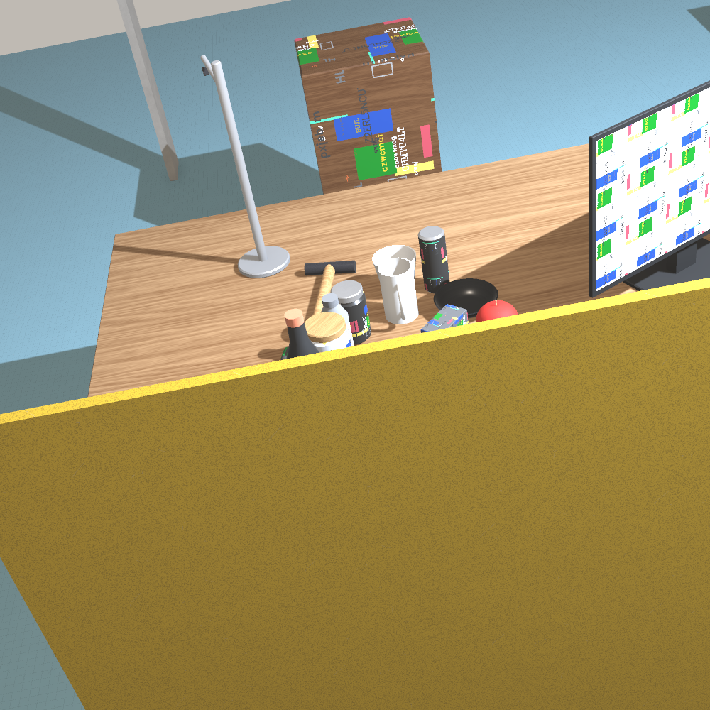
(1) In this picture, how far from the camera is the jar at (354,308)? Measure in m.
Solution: 1.82 m
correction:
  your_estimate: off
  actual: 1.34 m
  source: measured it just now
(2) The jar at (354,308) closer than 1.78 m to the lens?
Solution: yes
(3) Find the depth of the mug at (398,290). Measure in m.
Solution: 1.35 m
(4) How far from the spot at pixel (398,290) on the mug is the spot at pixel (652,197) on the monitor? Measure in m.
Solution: 0.36 m
